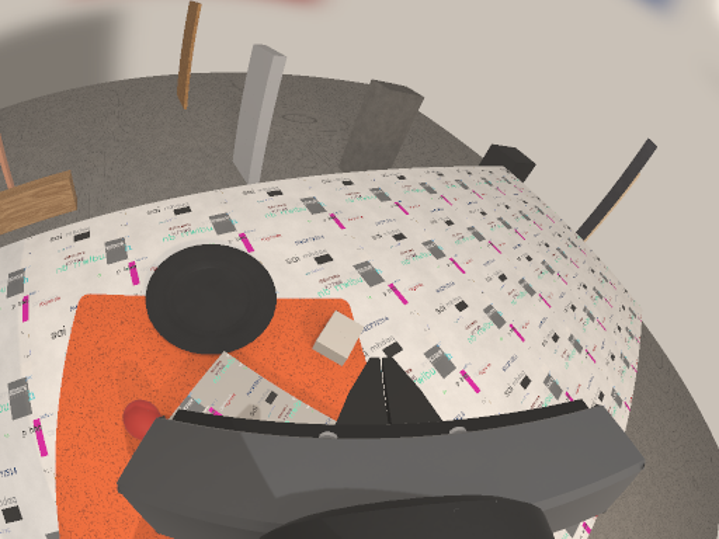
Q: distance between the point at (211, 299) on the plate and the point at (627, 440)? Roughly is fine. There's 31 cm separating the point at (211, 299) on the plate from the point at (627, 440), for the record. 31 cm
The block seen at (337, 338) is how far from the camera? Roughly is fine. around 28 cm
